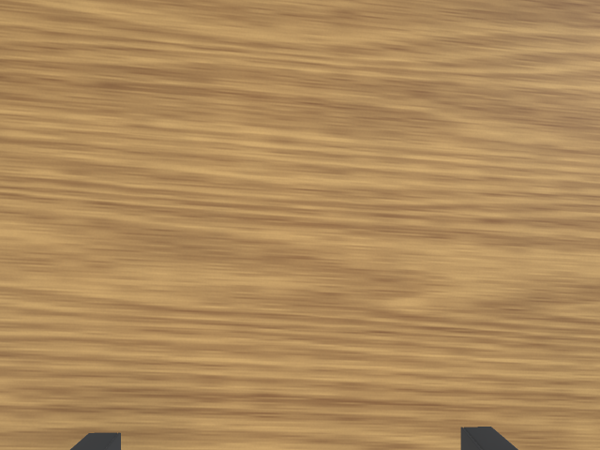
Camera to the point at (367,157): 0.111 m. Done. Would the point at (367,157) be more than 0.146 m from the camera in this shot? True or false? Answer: False.
